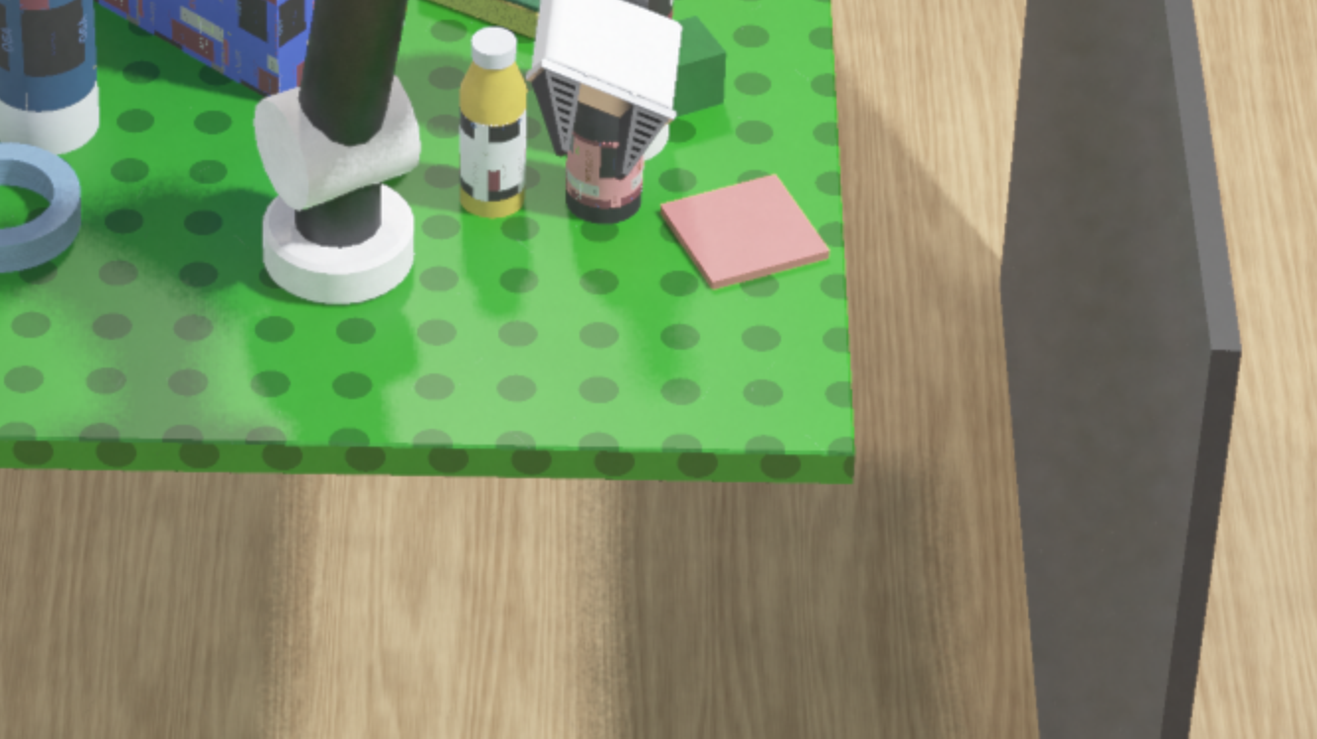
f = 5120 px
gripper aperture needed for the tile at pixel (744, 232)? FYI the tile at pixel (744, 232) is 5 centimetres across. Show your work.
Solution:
Physical size = 5.0 cm (from the question)
Answer: 5.0 cm
